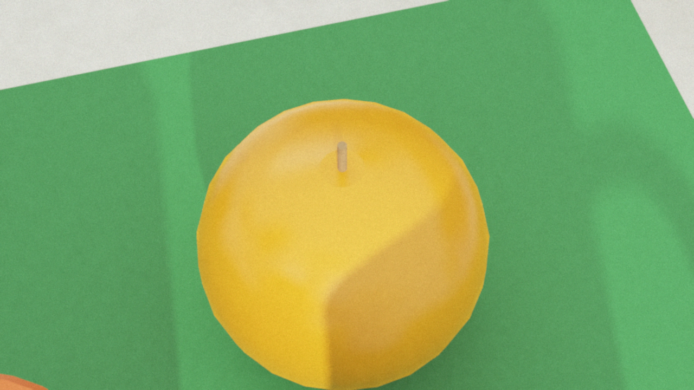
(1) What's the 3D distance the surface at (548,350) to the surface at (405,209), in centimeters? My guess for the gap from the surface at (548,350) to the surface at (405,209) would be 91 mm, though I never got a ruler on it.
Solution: 8.7 cm
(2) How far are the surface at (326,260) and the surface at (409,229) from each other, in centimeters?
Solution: 2.3 cm
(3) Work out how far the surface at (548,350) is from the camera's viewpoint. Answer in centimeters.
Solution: 36.8 cm
